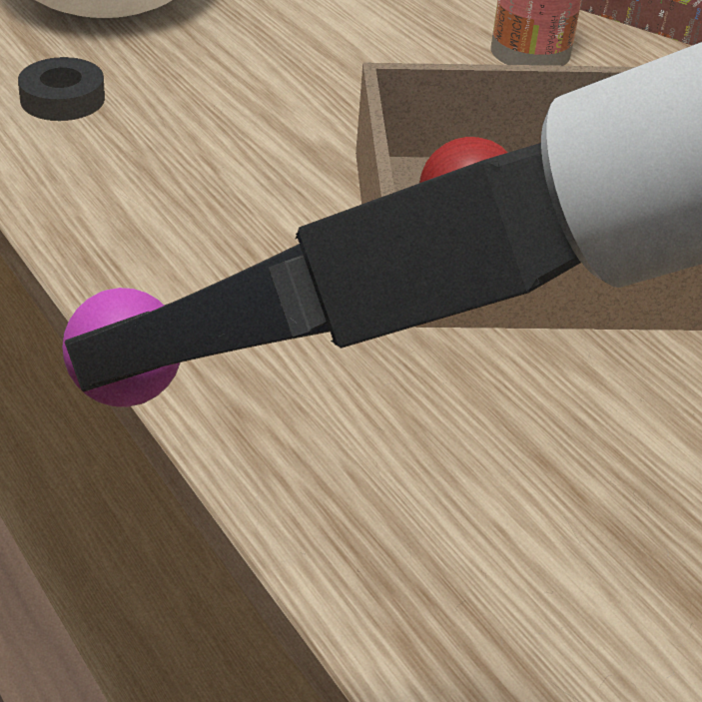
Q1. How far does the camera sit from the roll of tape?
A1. 99.1cm

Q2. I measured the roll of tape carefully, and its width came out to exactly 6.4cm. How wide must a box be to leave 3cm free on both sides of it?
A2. 12.4cm

